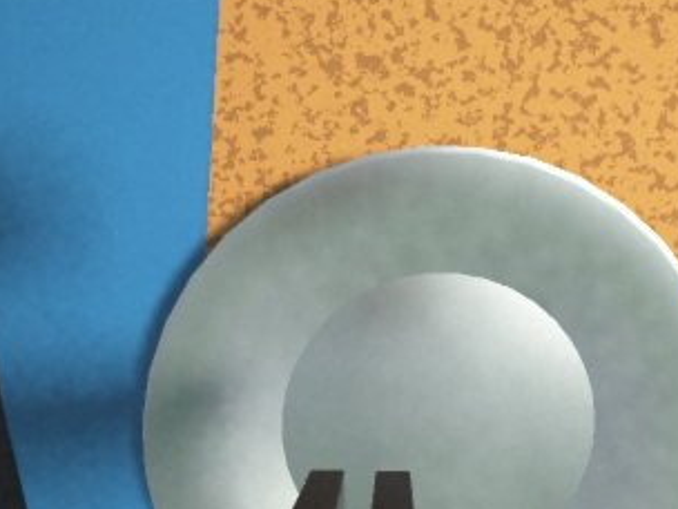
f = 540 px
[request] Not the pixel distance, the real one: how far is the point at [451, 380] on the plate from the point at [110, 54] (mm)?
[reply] 192 millimetres.
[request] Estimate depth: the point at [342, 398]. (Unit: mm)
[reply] 233 millimetres.
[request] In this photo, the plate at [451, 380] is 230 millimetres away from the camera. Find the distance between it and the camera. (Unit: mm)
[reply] 230 millimetres.
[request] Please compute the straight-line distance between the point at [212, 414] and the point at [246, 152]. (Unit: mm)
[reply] 109 millimetres.
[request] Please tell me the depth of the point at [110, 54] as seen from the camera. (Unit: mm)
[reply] 239 millimetres.
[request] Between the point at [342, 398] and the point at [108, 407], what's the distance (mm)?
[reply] 103 millimetres.
